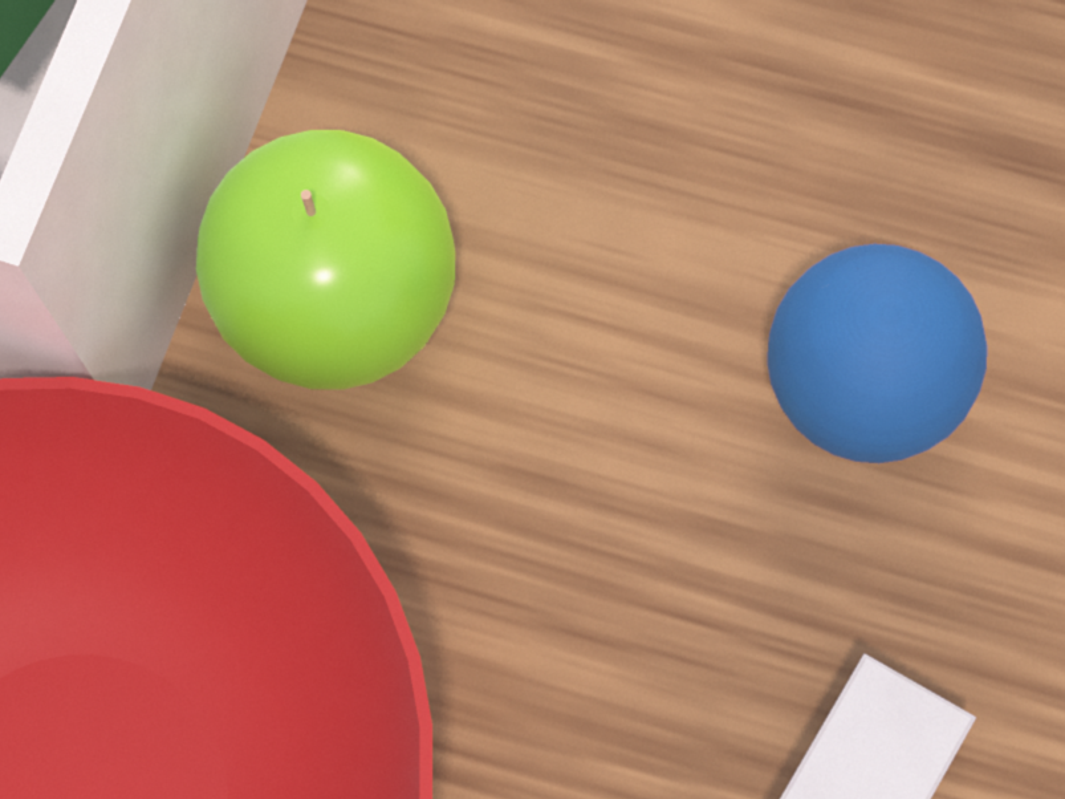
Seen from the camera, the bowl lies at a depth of 57.2 centimeters.
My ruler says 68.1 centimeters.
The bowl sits 68.1 centimeters from the camera.
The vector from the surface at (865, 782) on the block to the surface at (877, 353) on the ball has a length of 12.7 centimeters.
